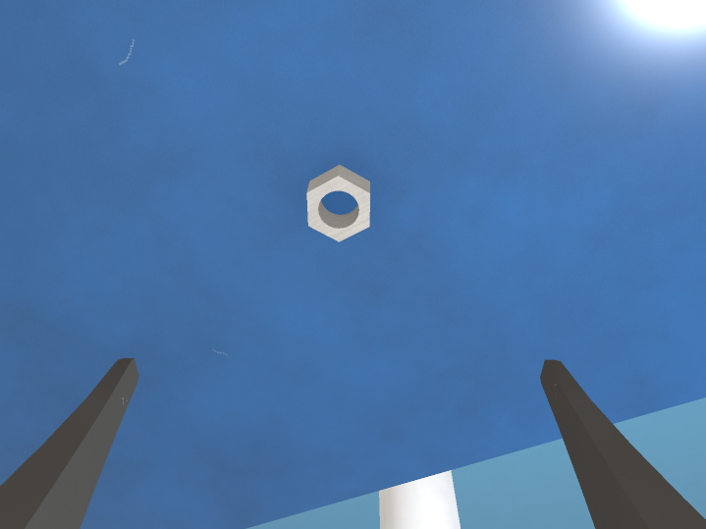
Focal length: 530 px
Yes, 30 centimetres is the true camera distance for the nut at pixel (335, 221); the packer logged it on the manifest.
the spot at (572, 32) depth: 26 centimetres
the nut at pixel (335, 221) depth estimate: 30 centimetres
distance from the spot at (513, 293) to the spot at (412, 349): 8 centimetres
